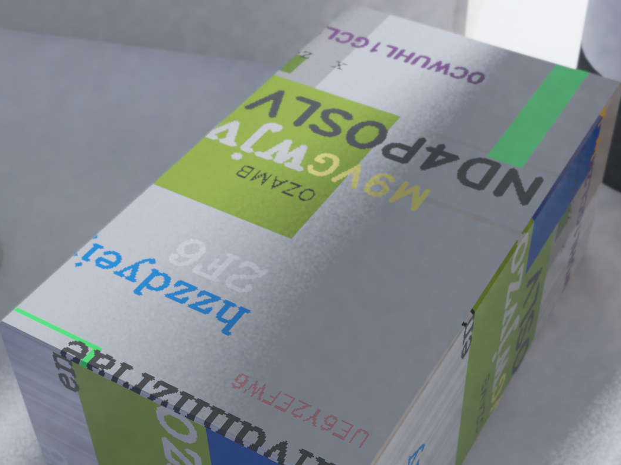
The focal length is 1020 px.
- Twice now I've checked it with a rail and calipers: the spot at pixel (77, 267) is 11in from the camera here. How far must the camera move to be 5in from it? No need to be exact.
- 6in
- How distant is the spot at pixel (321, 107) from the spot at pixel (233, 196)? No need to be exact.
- roughly 2in
